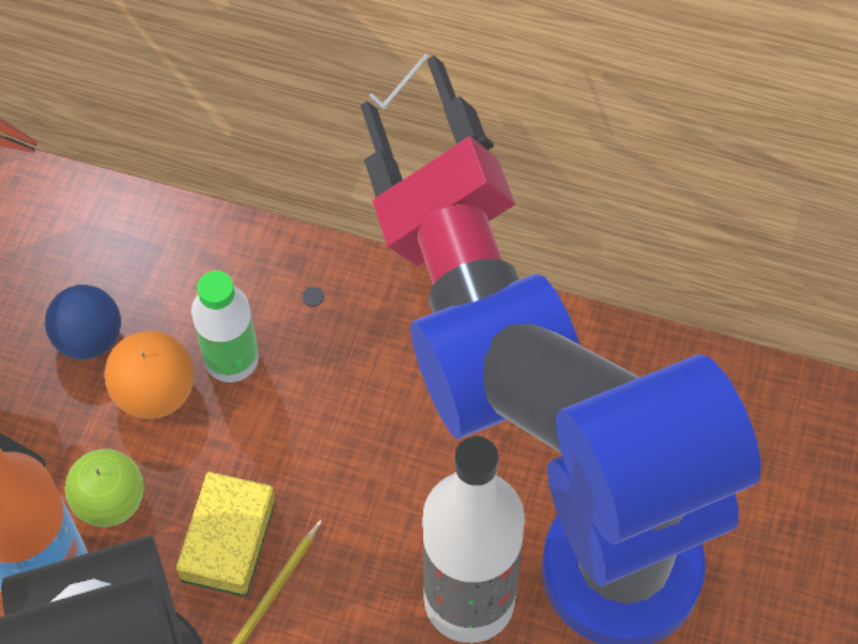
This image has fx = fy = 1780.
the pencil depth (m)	1.5
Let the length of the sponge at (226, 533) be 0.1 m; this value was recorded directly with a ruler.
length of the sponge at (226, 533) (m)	0.1
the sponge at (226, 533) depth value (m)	1.6
